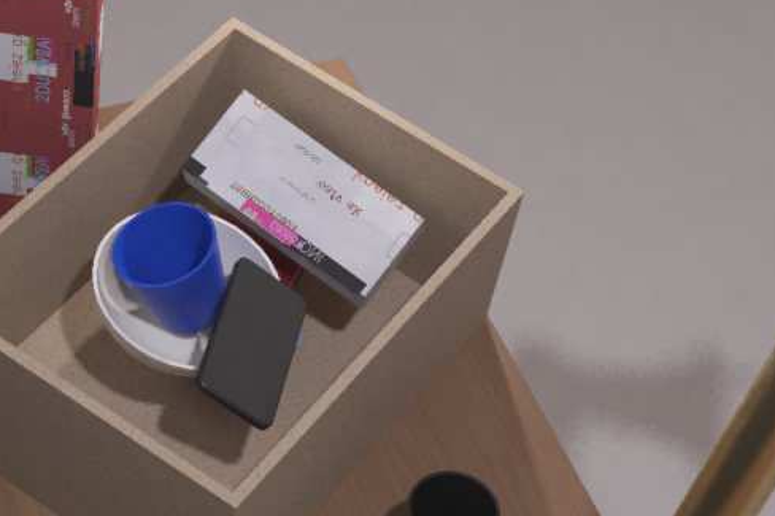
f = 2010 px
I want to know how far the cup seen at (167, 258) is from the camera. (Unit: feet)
5.4 feet.

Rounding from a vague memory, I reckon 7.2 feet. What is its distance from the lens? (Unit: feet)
5.4 feet.

